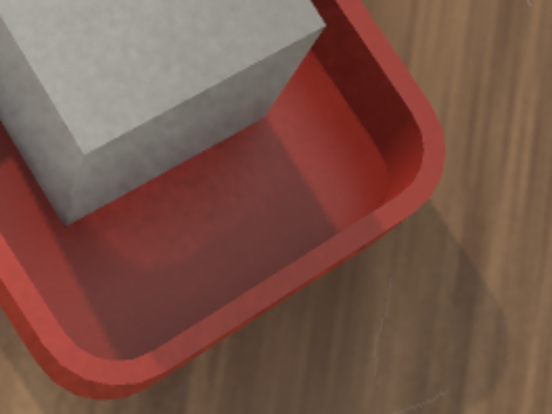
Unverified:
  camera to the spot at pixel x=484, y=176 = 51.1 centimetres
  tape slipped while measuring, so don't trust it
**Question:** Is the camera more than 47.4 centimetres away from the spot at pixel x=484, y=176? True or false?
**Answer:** false

